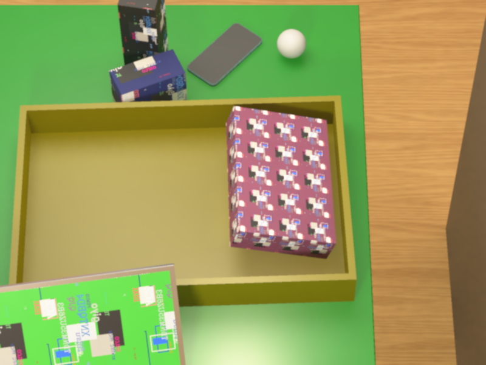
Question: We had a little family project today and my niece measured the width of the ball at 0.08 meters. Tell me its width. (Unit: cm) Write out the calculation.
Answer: True size = 8.0 cm (your figure)
No estimate is needed, so the answer is 8.0 cm.
